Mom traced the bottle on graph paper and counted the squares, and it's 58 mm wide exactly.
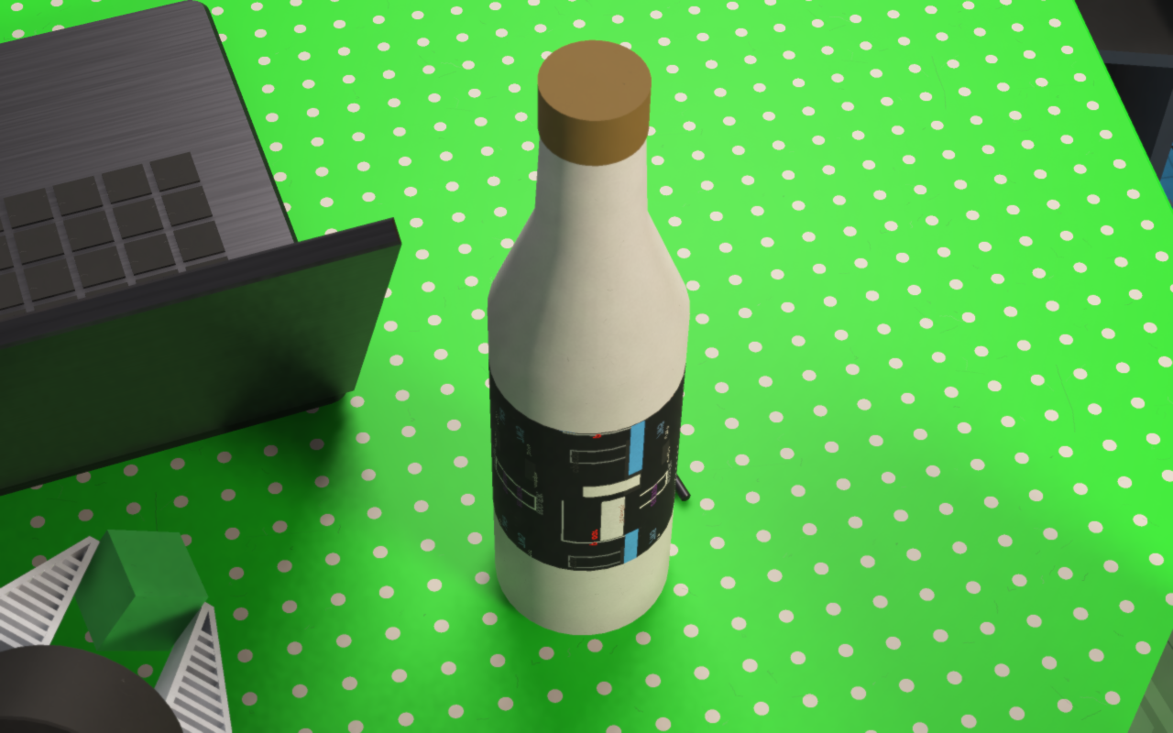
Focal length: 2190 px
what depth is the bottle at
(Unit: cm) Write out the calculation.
Physical size = 5.8 cm, as given
Edge pixels: (487, 337), (687, 337)
Apparent size = 687 - 487 = 200 px
Distance = focal length * physical size / apparent size = 2190 * 5.8 / 200 = 63.5 cm
